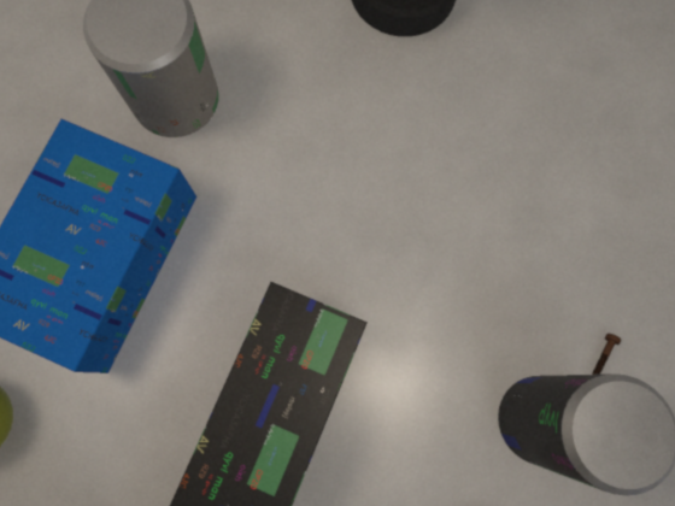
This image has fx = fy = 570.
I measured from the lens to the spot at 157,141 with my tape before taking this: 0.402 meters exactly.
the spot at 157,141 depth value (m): 0.402
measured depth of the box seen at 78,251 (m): 0.327
